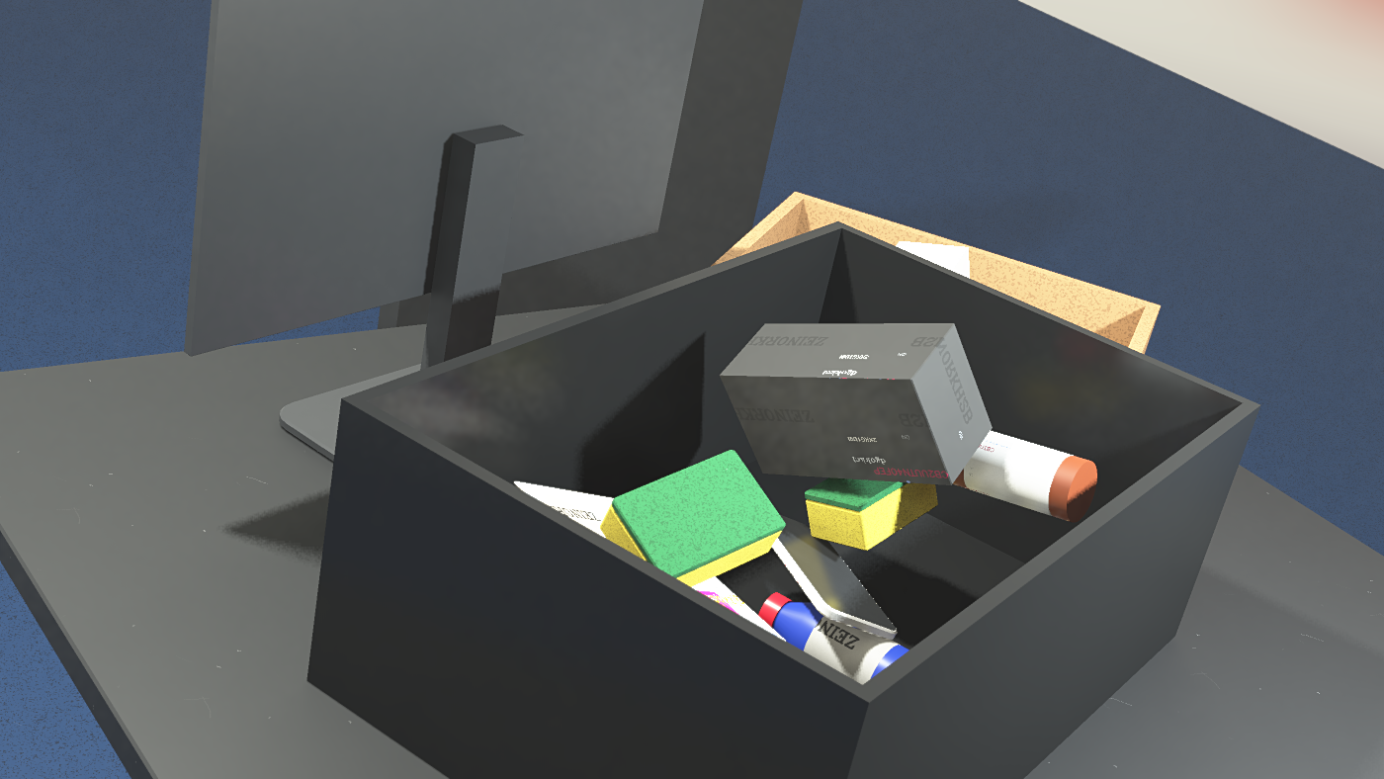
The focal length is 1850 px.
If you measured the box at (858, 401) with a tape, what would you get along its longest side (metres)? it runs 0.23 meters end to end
0.23 meters

